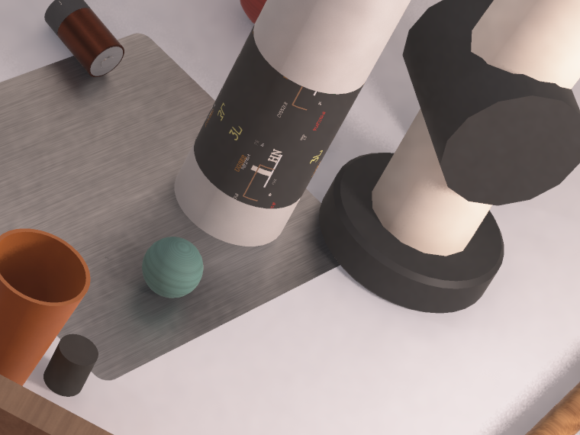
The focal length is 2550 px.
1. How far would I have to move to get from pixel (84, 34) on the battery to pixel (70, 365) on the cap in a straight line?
approx 0.3 m
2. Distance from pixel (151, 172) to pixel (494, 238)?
It's about 0.3 m.
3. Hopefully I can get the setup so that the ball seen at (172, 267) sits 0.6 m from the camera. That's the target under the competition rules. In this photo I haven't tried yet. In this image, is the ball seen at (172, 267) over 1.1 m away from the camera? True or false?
true
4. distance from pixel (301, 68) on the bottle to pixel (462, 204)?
About 0.2 m apart.
